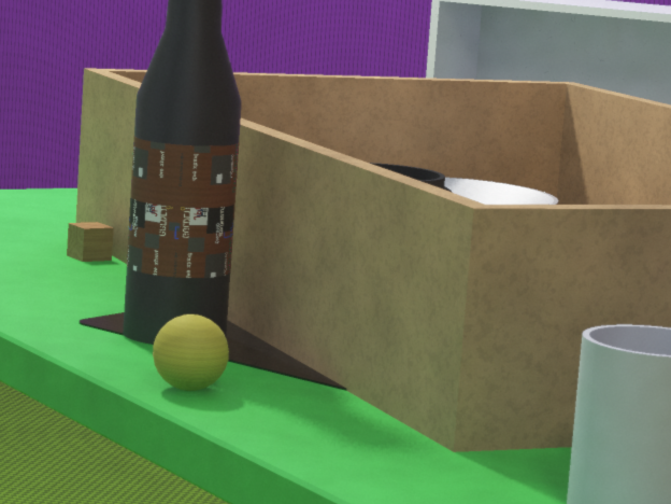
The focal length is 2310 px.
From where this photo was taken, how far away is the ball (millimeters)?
1193 millimeters

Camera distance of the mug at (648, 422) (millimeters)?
1004 millimeters

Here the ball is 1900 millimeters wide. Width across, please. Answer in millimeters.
Roughly 39 millimeters. The 1900 millimeters figure must have the wrong number or unit.

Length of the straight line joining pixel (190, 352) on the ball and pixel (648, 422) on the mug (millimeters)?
280 millimeters

